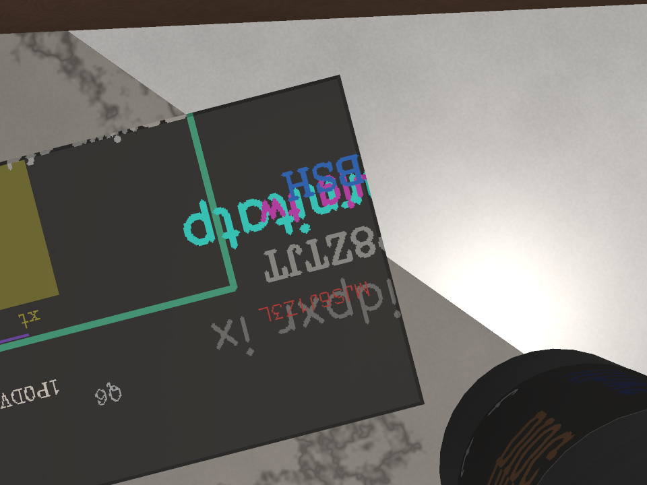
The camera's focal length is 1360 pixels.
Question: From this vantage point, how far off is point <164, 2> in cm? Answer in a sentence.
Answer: In camera coordinates, point <164, 2> has a depth of 31 centimetres.

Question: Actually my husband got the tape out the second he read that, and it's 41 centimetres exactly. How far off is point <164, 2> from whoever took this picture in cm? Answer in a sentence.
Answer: The distance from the camera to point <164, 2> is 41 centimetres.

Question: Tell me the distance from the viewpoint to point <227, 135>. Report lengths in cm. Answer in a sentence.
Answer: The range from the camera to point <227, 135> is 36 centimetres.

